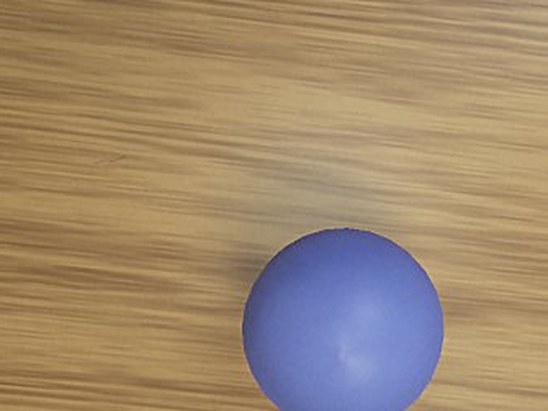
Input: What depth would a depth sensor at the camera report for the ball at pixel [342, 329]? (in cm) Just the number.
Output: 22.3
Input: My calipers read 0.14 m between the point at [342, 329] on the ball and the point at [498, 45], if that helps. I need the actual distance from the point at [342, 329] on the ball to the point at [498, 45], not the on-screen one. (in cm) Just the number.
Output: 14
